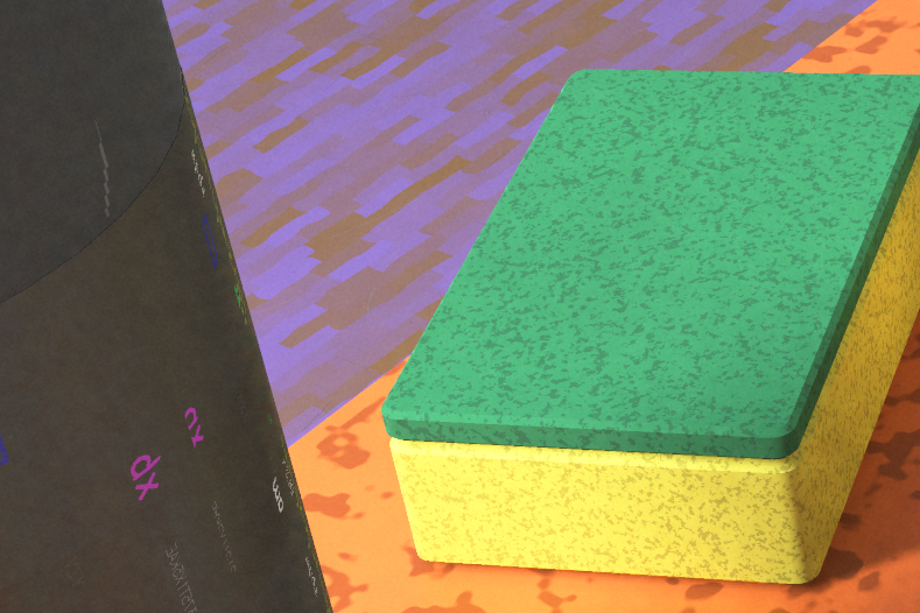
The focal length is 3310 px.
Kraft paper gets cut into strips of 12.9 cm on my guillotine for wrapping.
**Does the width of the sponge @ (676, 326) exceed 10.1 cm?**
nope

